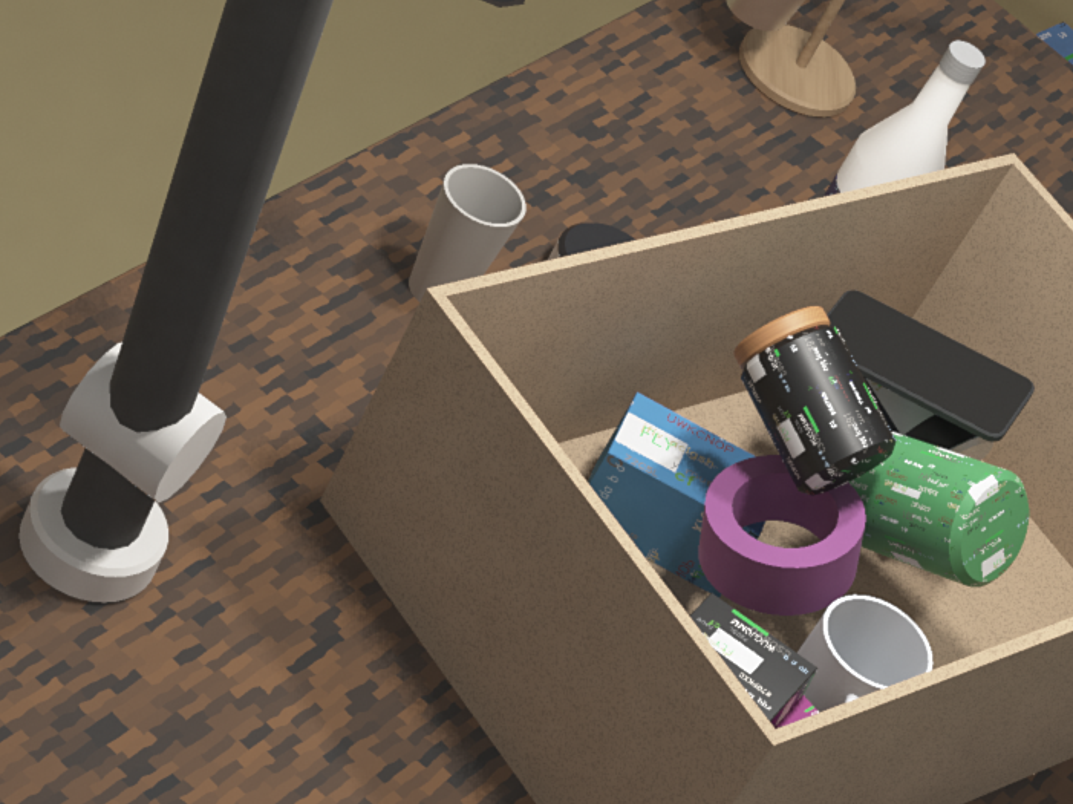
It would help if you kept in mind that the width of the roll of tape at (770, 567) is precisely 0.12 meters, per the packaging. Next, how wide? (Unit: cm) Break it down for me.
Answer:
Actual span ≈ 12.0 cm (given)
Answer: 12.0 cm
